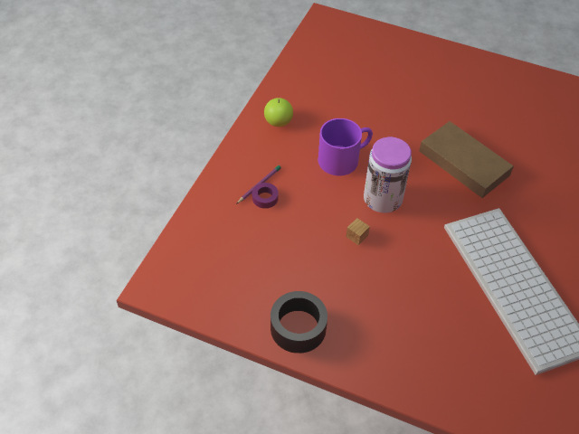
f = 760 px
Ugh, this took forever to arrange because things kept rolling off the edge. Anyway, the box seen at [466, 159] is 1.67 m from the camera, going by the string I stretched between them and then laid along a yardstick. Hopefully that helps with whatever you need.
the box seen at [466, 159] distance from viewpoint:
1.67 m.
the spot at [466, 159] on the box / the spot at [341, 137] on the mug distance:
0.28 m.
